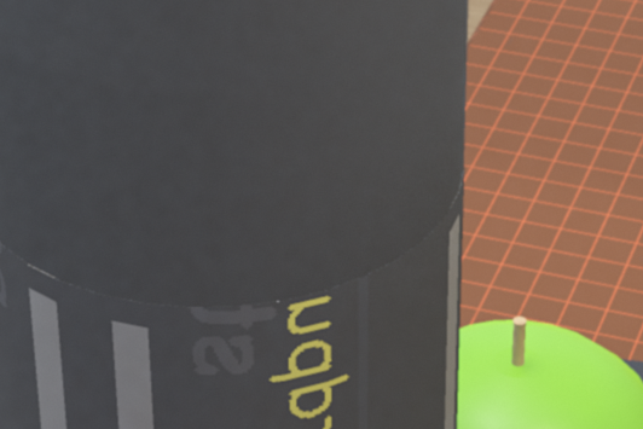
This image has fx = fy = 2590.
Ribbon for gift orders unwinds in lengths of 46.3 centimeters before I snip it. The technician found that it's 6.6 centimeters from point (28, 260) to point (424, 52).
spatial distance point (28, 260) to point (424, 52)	6.6 centimeters.
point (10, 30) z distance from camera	35.8 centimeters.
